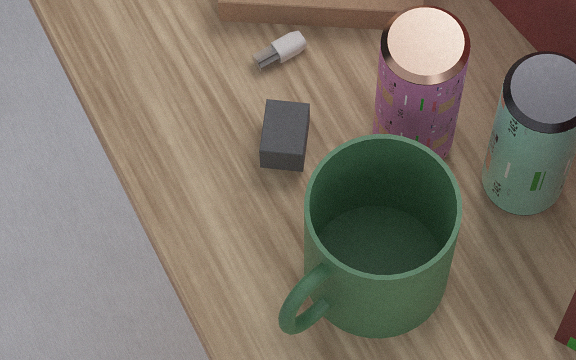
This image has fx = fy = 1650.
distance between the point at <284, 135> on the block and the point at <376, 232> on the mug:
3.4 inches
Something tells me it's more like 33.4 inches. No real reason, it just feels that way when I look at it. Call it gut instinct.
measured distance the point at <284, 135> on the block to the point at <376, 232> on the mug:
3.4 inches
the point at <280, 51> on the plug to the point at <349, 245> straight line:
5.6 inches
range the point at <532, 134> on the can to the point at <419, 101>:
2.8 inches
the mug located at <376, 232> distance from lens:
41.8 inches
